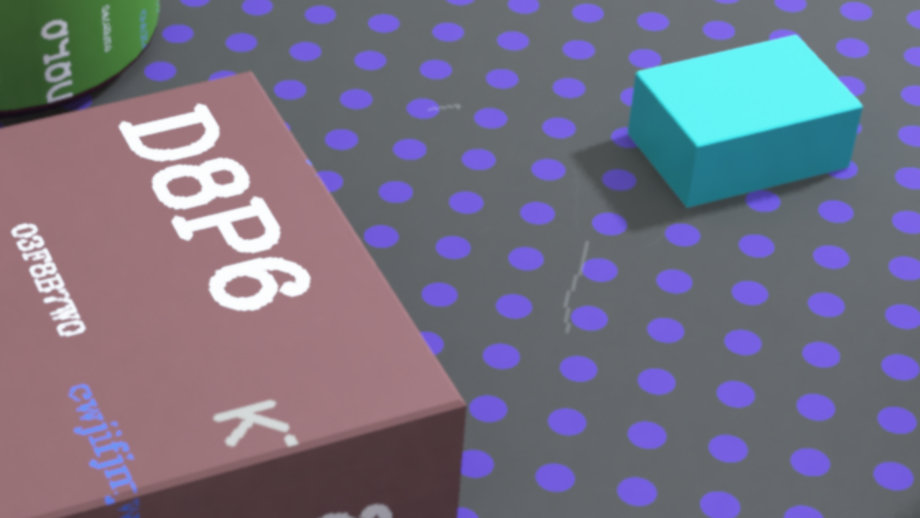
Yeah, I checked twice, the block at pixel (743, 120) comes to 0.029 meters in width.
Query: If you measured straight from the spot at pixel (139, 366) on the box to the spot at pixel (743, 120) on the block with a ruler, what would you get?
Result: Around 0.141 meters
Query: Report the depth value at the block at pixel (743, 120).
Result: Around 0.423 meters
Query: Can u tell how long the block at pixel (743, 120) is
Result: Around 0.041 meters
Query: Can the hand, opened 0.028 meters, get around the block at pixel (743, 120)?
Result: Nope
